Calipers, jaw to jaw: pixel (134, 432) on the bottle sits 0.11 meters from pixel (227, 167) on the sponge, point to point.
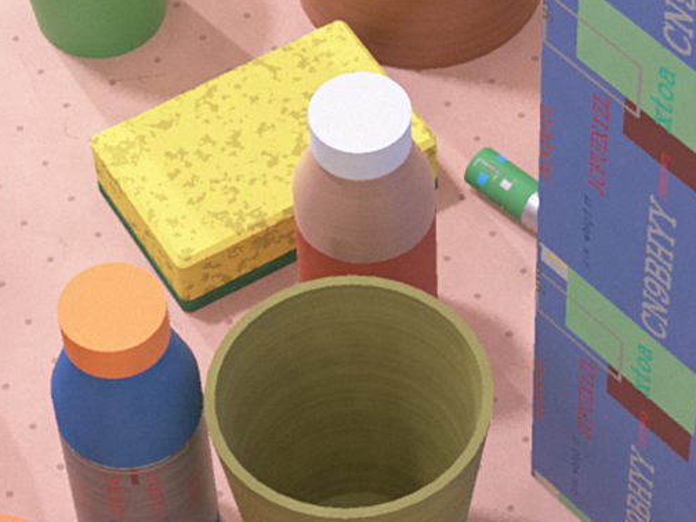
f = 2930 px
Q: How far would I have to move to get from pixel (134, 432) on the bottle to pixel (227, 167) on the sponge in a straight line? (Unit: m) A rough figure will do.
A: 0.11 meters
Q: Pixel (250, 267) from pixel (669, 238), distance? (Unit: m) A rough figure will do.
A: 0.16 meters
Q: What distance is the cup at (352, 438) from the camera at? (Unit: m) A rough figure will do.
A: 0.63 meters
